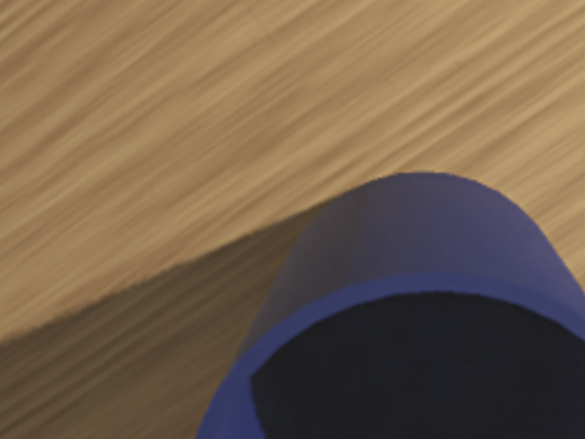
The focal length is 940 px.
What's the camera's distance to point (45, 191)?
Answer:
about 0.264m
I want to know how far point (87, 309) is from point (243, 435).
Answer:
about 0.092m
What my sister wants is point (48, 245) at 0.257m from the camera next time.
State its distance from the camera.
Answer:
about 0.267m
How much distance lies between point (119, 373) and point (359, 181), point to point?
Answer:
about 0.087m
